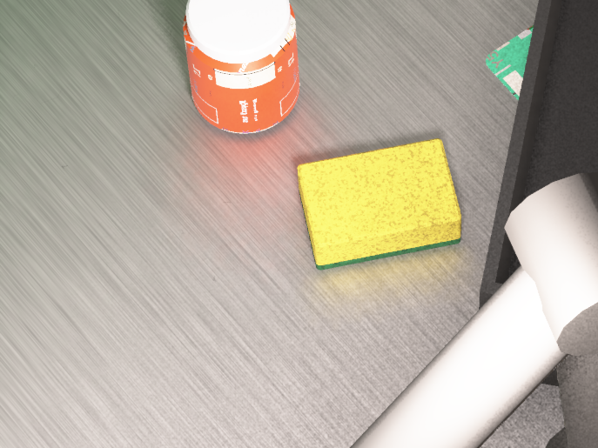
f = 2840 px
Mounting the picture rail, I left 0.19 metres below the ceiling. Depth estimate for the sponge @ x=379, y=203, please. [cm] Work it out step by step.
Real size ≈ 10.5 cm
Endpoints: (305, 218), (453, 189)
Size in pixels = sqrt((453 - 305)^2 + (218 - 189)^2) = 151 px
Distance = focal length * real size / size in pixels = 2840 * 10.5 / 151 = 197.5 cm
